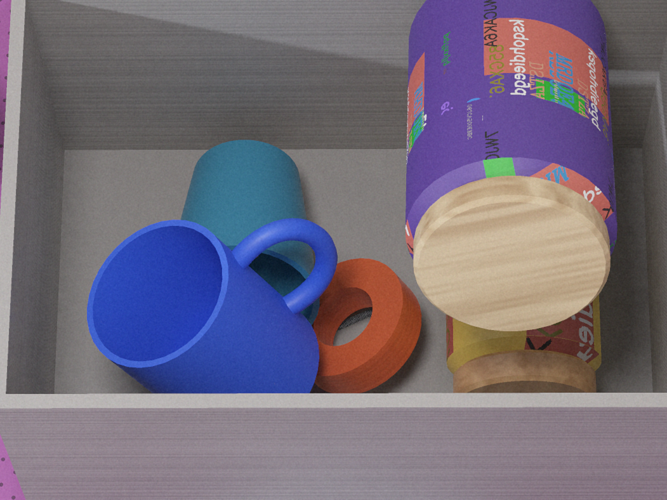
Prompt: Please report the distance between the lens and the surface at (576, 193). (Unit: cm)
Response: 112

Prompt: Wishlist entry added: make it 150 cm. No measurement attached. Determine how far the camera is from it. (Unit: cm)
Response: 112

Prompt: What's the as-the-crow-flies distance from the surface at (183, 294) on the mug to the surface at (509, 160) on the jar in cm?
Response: 22

